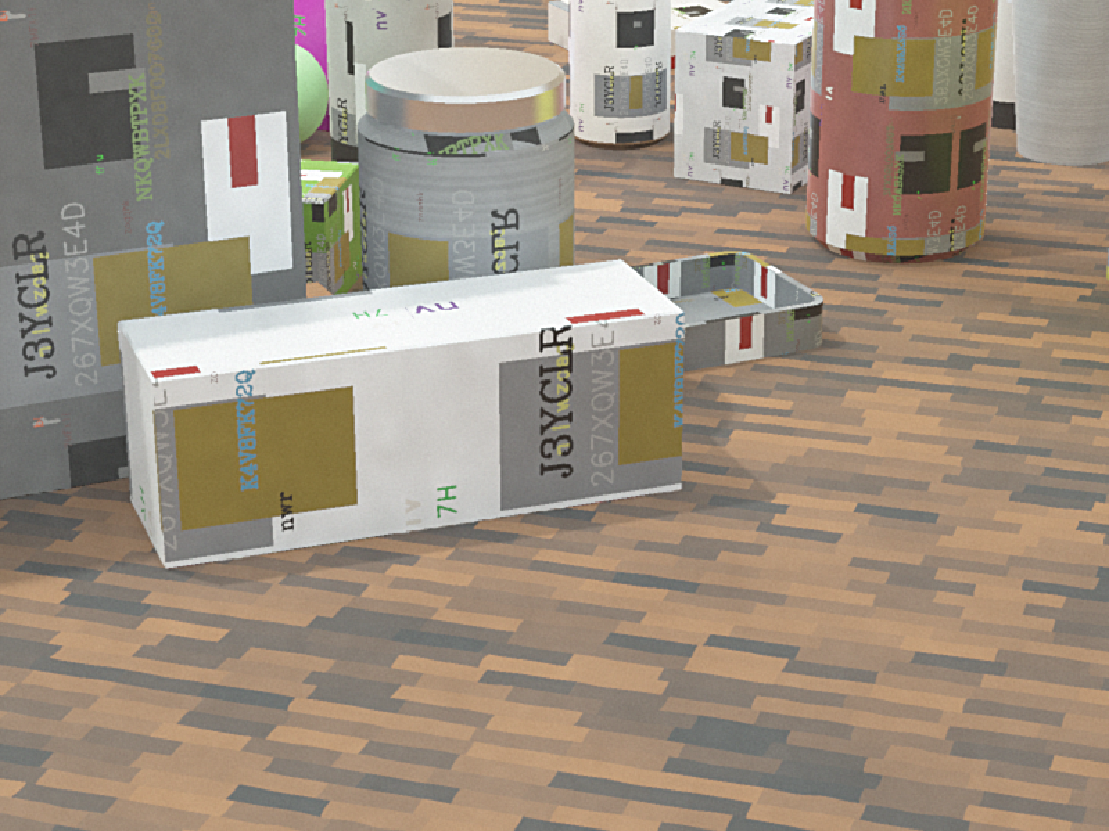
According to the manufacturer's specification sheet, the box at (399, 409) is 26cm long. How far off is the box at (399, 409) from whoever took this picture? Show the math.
Real span = 26.0 cm (as stated)
Edges: (127, 447), (683, 378)
Apparent span = √((683 - 127)² + (447 - 378)²) = 560 px
Focal length ≈ 2540 px
Distance from the camera = focal length × real span / apparent span = 2540 × 26.0 / 560 = 117.9 cm
